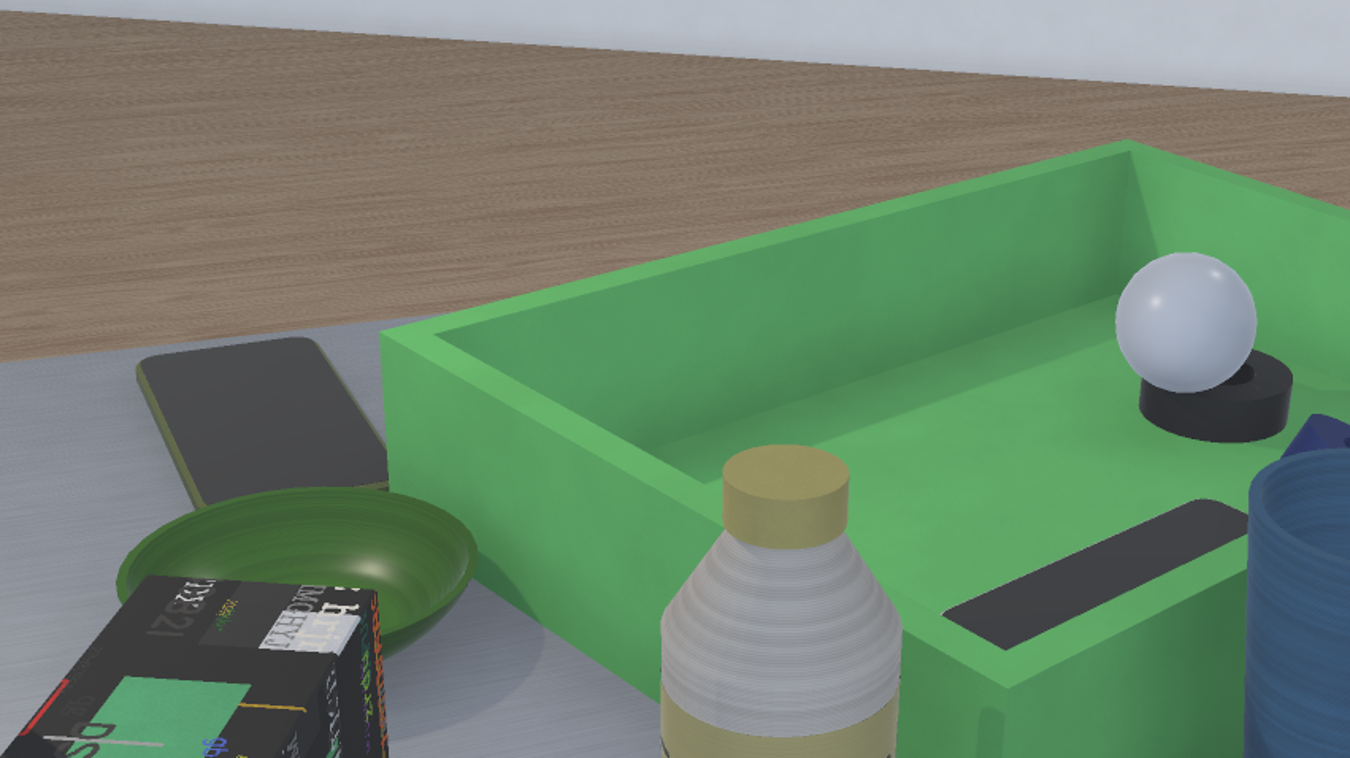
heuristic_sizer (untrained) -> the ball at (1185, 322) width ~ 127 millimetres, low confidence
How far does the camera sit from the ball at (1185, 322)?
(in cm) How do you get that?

Physical size ≈ 5.5 cm
Edges: (1116, 322), (1255, 322)
Apparent size = 1255 - 1116 = 139 px
Focal length ≈ 2030 px
Depth = focal length * physical size / apparent size = 2030 * 5.5 / 139 = 80.3 cm
